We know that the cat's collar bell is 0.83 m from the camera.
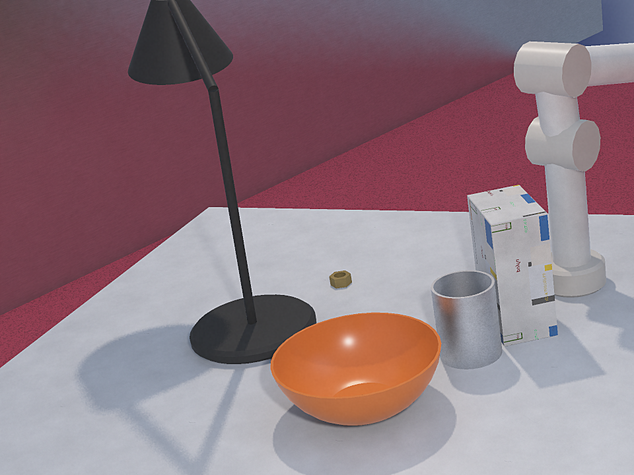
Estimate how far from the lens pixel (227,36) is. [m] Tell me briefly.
The depth of pixel (227,36) is 4.28 m.
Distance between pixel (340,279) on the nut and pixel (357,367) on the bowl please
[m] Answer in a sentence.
From pixel (340,279) on the nut to pixel (357,367) on the bowl it is 0.25 m.
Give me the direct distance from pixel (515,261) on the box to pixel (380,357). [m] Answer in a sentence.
The 3D distance between pixel (515,261) on the box and pixel (380,357) comes to 0.19 m.
